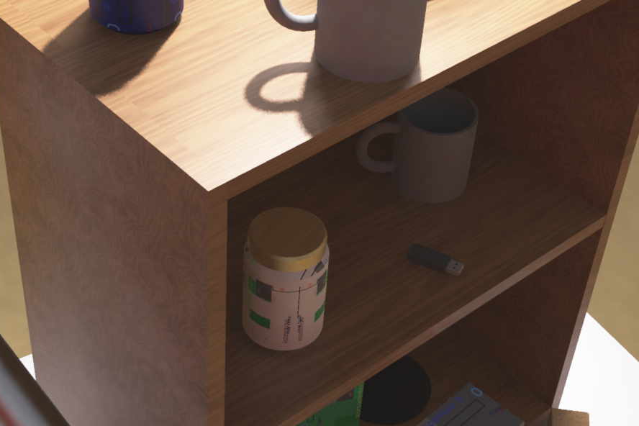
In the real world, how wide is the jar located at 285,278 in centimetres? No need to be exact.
~6 centimetres
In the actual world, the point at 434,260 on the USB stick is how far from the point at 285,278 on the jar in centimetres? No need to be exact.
~18 centimetres
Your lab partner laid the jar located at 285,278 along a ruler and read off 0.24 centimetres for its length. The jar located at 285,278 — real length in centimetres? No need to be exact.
It looks closer to 11 centimetres, so I'd double-check that 0.24 centimetres.
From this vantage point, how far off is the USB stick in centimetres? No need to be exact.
~110 centimetres
